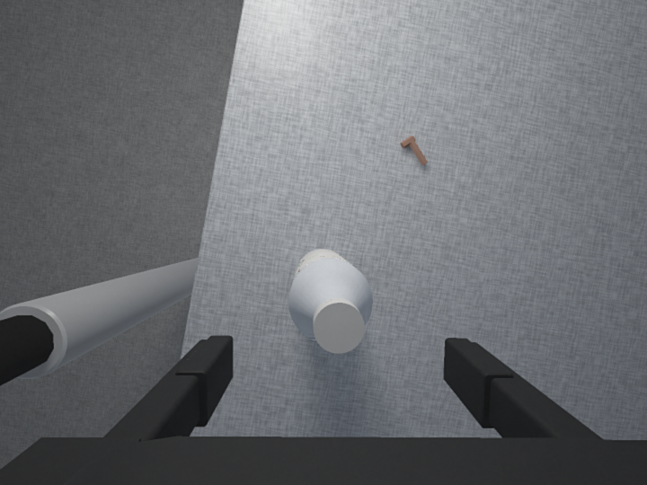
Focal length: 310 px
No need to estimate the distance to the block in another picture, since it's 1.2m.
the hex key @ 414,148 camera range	0.388m
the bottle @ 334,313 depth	0.182m
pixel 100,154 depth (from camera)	1.108m
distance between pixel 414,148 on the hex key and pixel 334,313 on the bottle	0.28m
